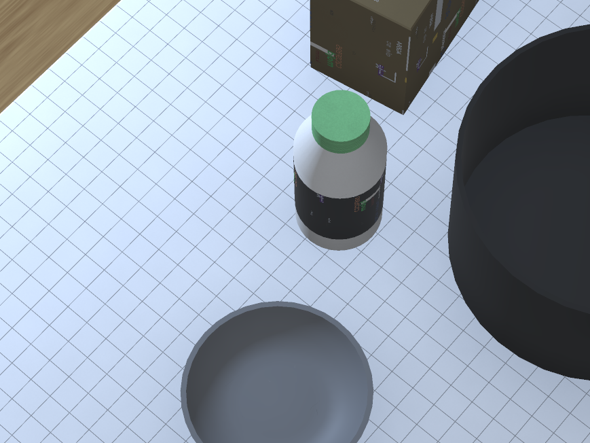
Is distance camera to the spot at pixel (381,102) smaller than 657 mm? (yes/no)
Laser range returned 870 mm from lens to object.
No.
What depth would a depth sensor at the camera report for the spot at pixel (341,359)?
801 mm.
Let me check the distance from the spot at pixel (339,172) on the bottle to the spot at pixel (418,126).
110 mm.
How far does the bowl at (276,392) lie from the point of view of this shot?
801 mm.
